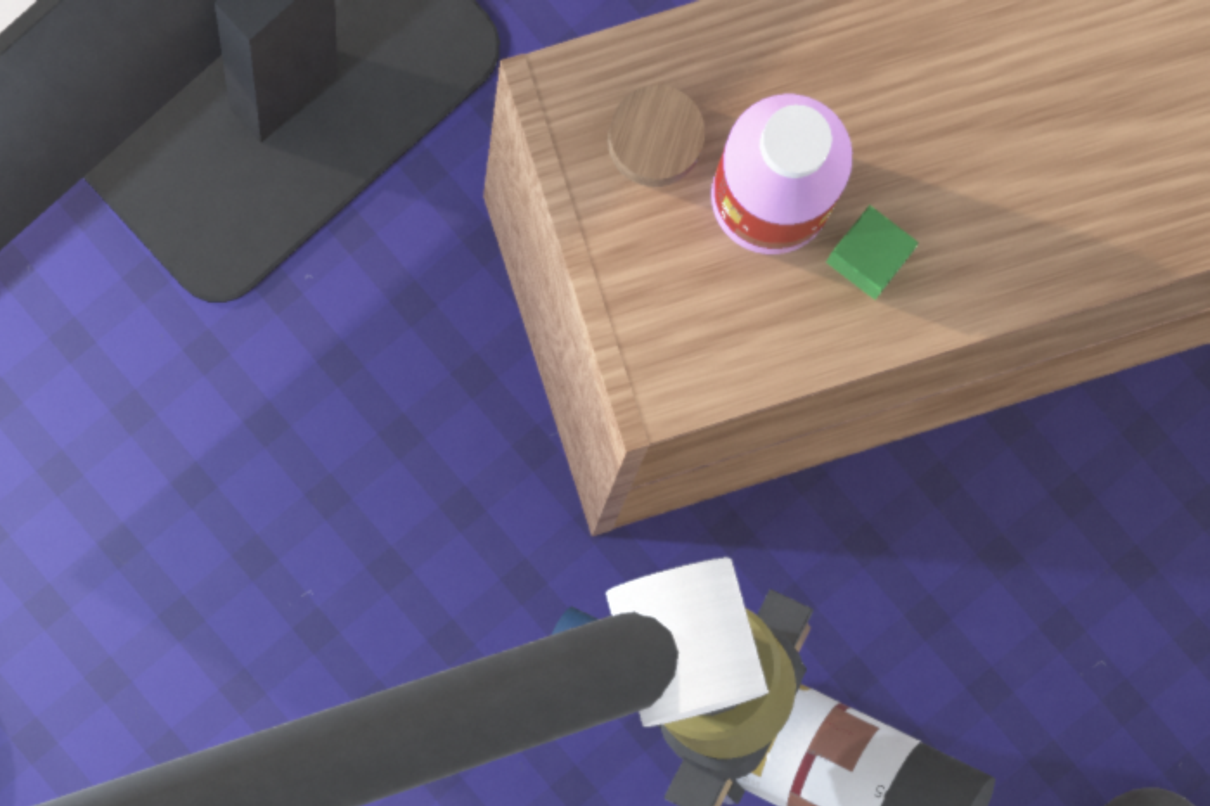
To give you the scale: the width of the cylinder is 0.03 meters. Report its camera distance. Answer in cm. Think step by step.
Physical size = 3.0 cm (from the question)
Opposite edges: (608, 135), (703, 135)
Apparent size = 703 − 608 = 95 px
Focal length ≈ 5110 px
Distance = focal length × physical size ÷ apparent size = 5110 × 3.0 ÷ 95 = 161.4 cm
